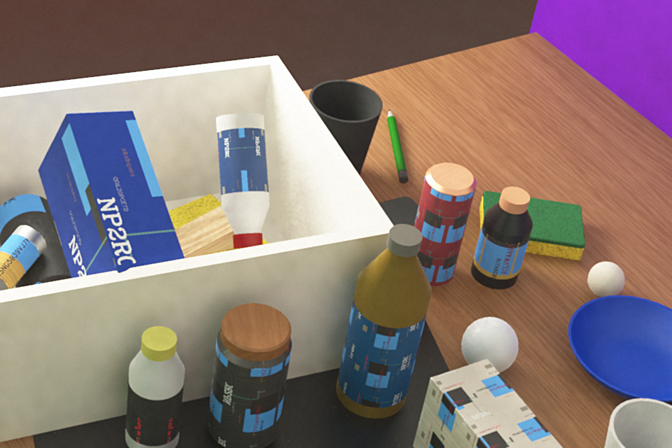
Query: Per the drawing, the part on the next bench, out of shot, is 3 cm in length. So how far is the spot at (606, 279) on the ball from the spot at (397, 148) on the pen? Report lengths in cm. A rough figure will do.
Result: 32
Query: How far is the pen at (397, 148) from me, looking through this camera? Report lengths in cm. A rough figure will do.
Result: 162
